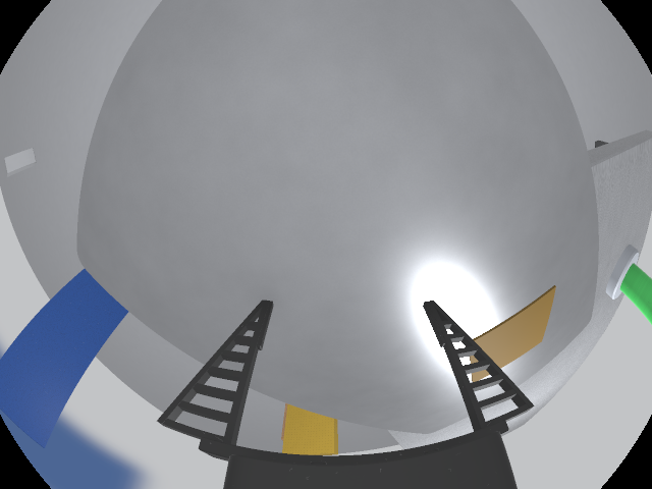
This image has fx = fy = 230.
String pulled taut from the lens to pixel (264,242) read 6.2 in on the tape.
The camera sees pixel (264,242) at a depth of 6.2 in.
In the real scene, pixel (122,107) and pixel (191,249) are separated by 5.3 in, point to point.
